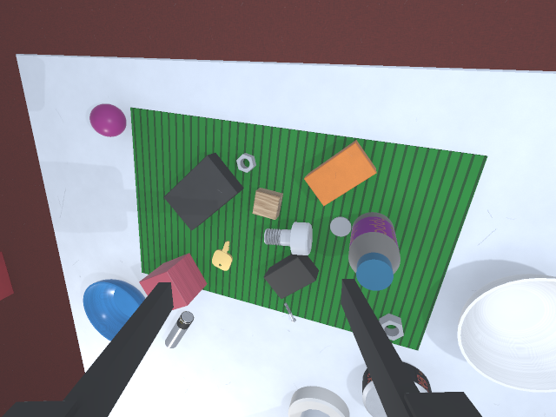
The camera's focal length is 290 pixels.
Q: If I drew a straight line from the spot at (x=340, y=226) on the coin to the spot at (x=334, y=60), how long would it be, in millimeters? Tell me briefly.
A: Close to 965 millimeters.
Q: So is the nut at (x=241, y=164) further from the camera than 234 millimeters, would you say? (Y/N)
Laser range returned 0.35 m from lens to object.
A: Y
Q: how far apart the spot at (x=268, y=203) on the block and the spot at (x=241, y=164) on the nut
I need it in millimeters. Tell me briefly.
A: 56 millimeters
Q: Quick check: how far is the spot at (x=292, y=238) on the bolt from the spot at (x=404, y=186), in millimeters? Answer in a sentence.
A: I get 132 millimeters.
